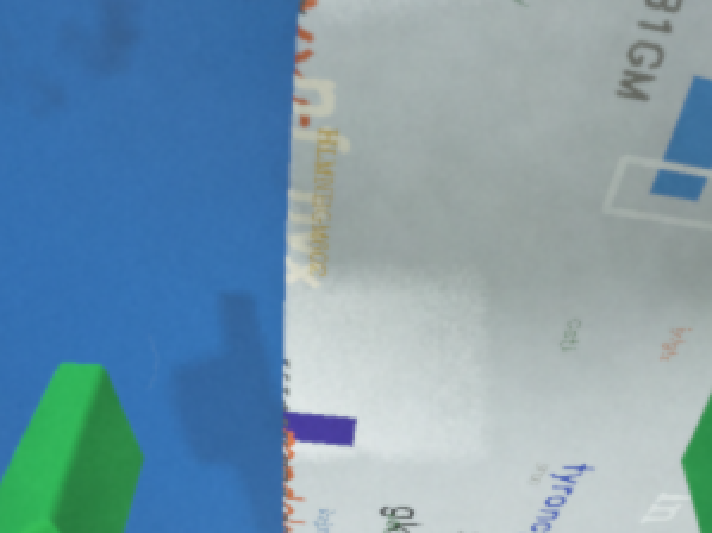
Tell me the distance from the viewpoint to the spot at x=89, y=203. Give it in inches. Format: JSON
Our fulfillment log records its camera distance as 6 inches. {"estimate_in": 6}
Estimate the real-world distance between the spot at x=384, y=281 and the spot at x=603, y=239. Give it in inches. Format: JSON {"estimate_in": 1.3}
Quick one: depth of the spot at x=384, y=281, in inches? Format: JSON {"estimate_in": 4.4}
